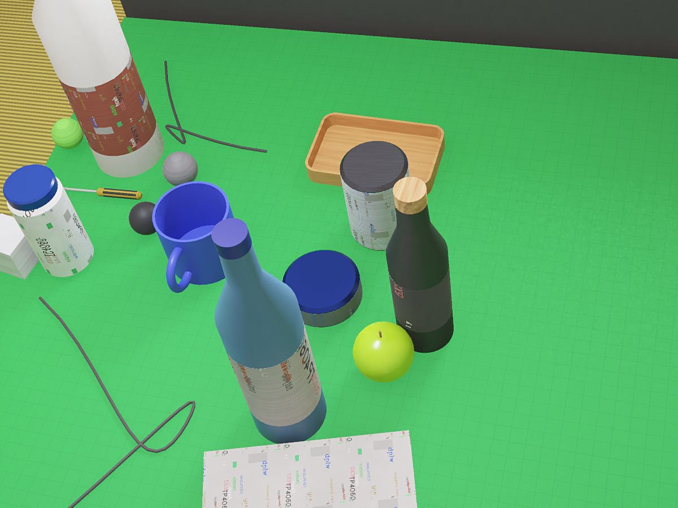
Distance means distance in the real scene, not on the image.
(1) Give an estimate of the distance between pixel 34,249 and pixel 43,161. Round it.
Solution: Around 42 inches.
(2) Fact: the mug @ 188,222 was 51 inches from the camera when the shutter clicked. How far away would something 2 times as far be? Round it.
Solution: That would be 102 inches.
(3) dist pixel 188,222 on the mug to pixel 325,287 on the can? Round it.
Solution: Straight line: 8 inches.
